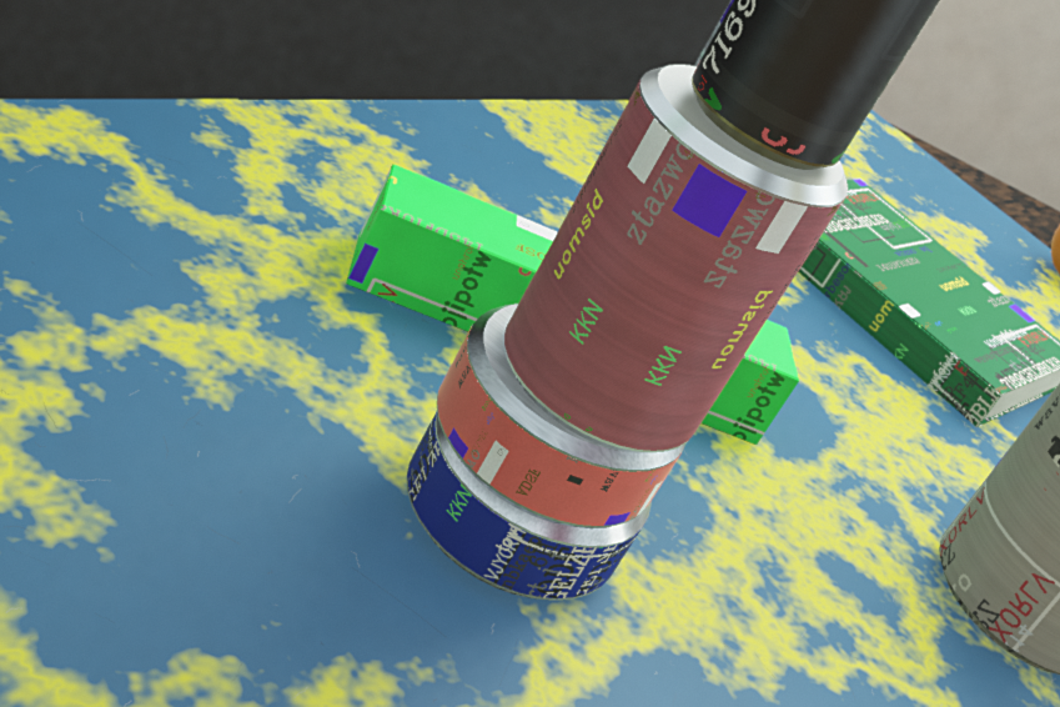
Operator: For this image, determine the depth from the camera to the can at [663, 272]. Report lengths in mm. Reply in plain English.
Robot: 430 mm, roughly.
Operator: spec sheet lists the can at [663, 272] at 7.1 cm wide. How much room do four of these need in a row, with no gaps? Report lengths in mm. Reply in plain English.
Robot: Going by the figure you gave, it's 284 mm.
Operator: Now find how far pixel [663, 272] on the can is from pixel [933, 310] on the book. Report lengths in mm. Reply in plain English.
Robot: It comes to 420 mm.
